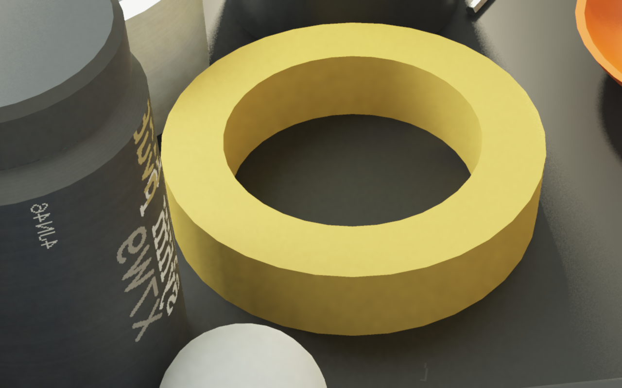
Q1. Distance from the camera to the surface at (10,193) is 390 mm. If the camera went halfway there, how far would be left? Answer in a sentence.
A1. Going by the figure you gave, it's 195 mm.

